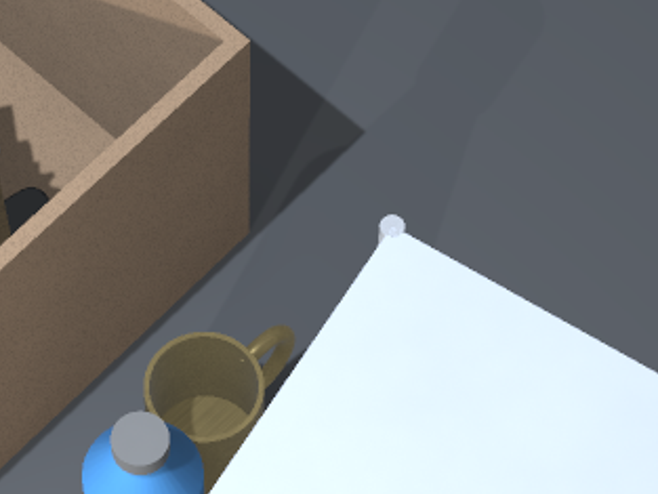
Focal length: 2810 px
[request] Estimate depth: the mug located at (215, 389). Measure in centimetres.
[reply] 159.3 cm.
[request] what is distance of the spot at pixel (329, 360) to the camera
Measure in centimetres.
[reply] 101.8 cm.
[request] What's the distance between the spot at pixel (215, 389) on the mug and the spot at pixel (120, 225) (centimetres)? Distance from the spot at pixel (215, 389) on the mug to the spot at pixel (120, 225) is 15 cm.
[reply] 15 cm.
